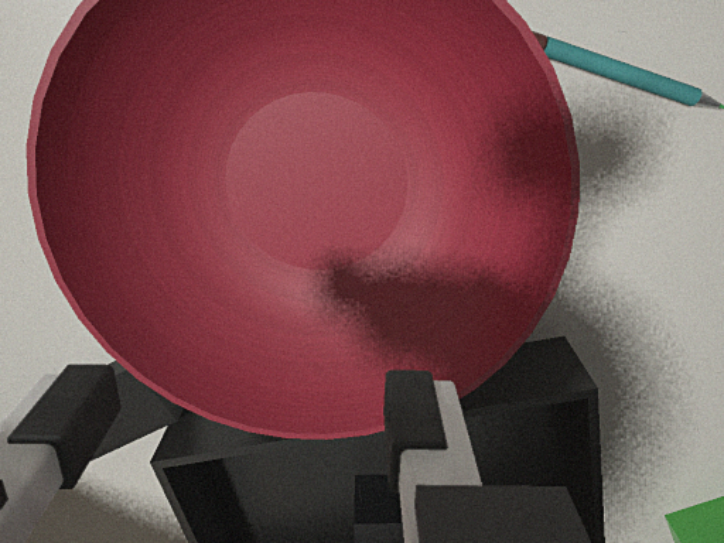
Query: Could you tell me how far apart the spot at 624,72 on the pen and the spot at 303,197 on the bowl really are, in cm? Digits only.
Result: 14.2
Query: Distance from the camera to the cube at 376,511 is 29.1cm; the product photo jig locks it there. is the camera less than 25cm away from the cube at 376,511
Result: No.
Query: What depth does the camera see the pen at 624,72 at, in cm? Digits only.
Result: 22.1
